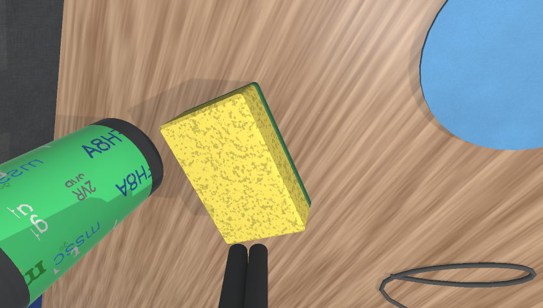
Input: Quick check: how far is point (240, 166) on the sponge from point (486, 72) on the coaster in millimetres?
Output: ~135 millimeters
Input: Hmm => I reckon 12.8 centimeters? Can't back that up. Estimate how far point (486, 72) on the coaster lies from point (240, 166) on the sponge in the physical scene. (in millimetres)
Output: ~135 millimeters
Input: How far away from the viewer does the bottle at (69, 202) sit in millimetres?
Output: ~157 millimeters
